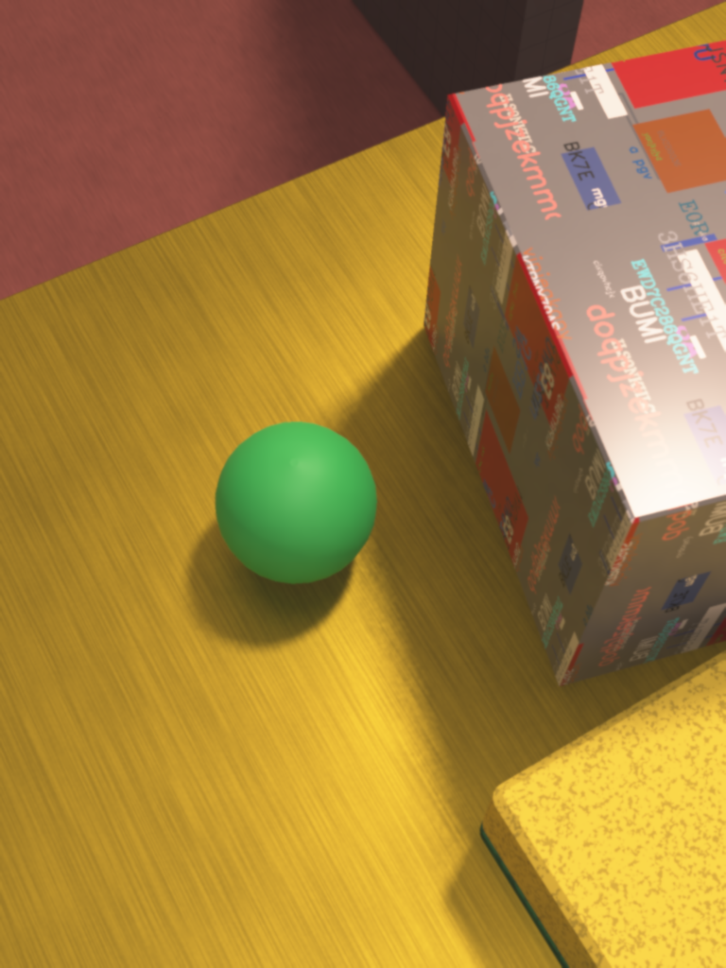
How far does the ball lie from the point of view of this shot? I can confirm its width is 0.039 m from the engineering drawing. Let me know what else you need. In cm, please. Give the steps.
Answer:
Physical size ≈ 3.9 cm, as given
Edges: (216, 502), (376, 502)
Size in the image = 376 − 216 = 160 px
Focal length ≈ 1310 px
Distance = focal length × physical size / size in the image = 1310 × 3.9 / 160 = 31.9 cm
